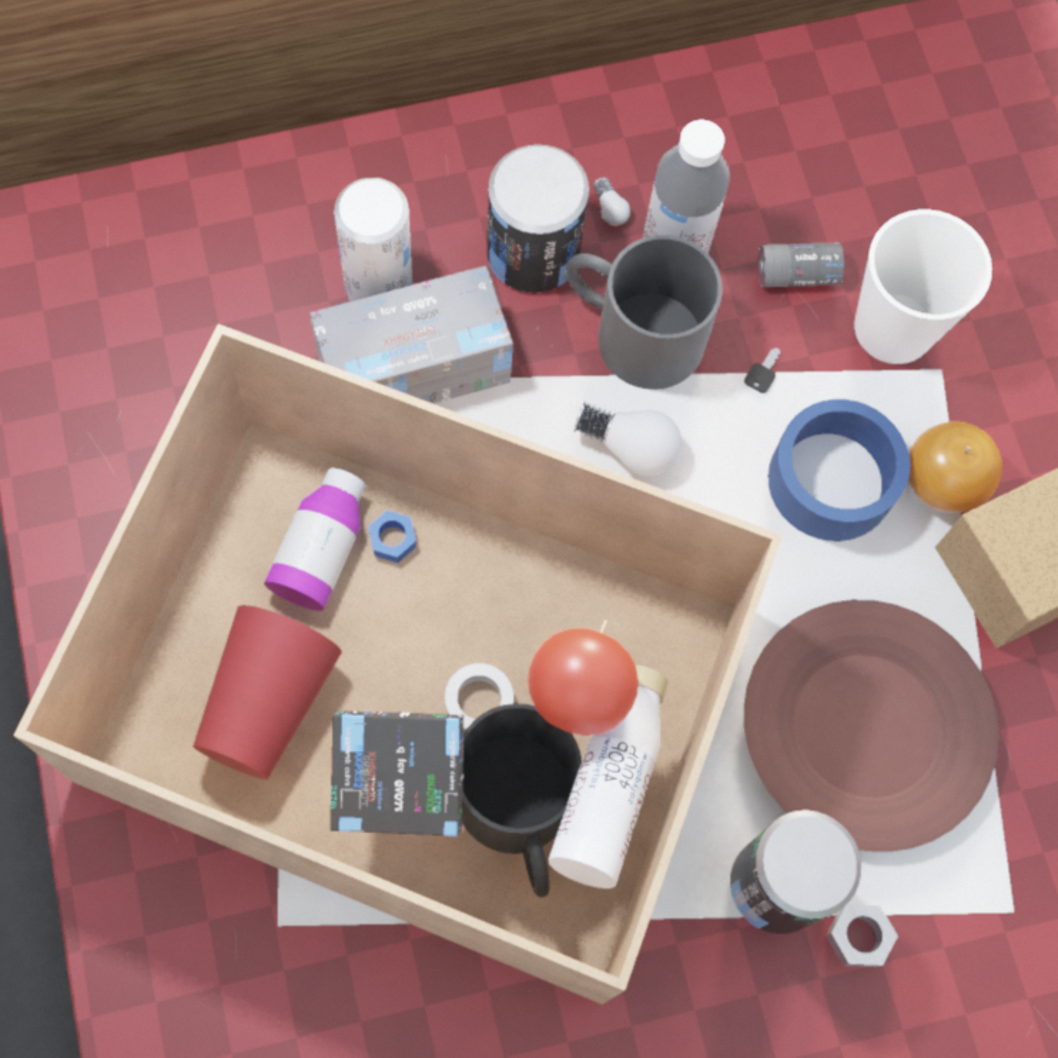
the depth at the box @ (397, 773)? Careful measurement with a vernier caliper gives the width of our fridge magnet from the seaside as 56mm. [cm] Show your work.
Real size ≈ 8.4 cm
Endpoints: (331, 771), (462, 775)
Size in pixels = √((462 - 331)² + (775 - 771)²) = 131 px
Focal length ≈ 1720 px
Distance from the camera = focal length · real size / size in pixels = 1720 · 8.4 / 131 = 110.3 cm
